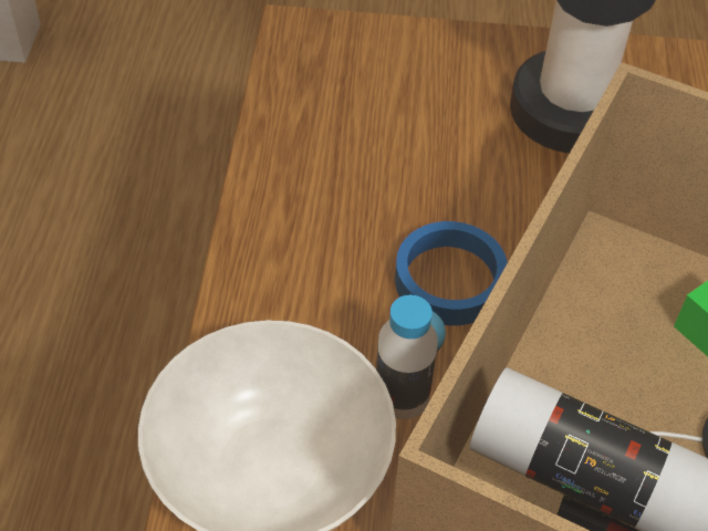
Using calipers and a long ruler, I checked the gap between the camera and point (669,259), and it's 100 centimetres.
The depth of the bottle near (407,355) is 83 centimetres.
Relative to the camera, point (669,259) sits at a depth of 100 centimetres.
